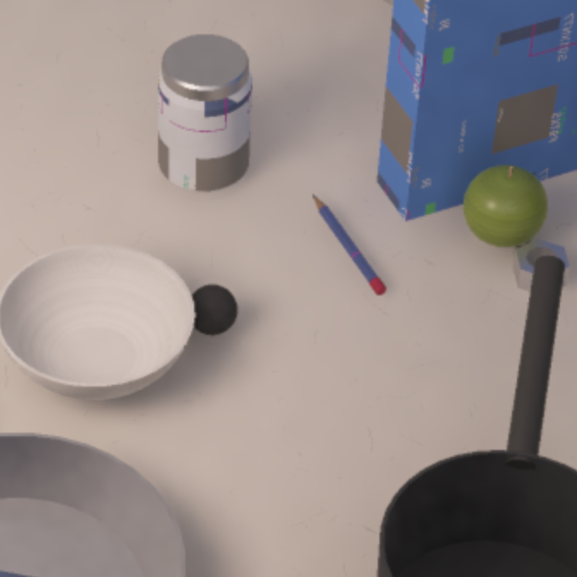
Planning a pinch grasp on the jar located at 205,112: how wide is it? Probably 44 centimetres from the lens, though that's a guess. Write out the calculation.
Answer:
Depth ≈ 184.8 cm
Edges: (158, 113), (249, 113)
Size in pixels = 249 - 158 = 91 px
Focal length ≈ 2330 px
True size = depth * size in pixels / focal length = 184.8 * 91 / 2330 = 7.2 cm
